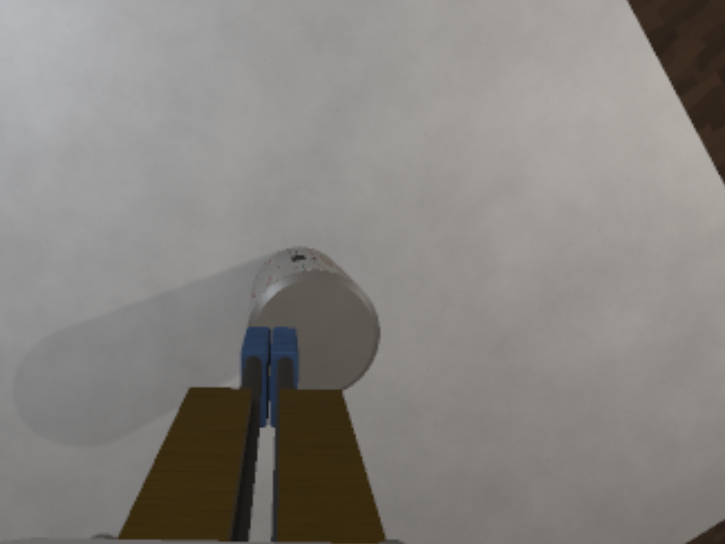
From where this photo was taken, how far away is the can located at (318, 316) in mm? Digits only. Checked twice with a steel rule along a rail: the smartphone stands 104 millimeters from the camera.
233
